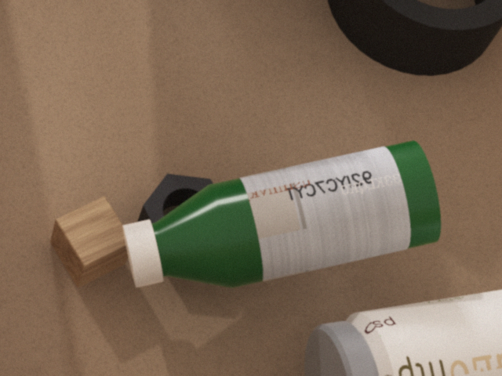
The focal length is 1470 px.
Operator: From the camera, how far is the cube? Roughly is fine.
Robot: ~70 cm
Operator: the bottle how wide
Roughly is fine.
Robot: ~5 cm
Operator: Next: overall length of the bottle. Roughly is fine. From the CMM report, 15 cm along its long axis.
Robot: 15 cm
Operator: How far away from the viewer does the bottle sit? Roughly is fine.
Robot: ~69 cm
